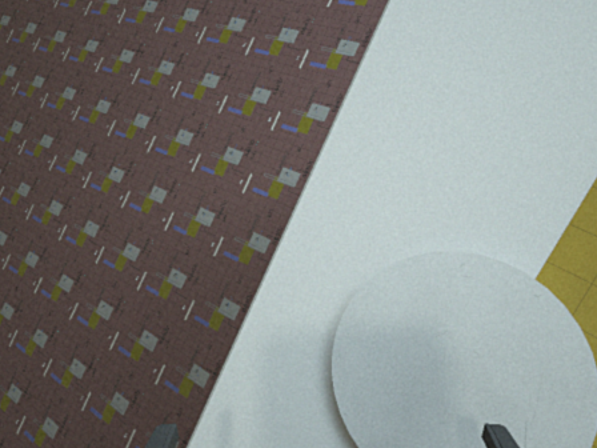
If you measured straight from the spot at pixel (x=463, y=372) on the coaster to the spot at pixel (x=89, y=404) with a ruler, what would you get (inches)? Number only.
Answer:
59
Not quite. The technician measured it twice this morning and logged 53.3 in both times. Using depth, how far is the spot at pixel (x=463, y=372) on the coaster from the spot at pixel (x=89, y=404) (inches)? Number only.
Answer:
53.3
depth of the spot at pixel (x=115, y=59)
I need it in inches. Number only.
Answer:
56.2
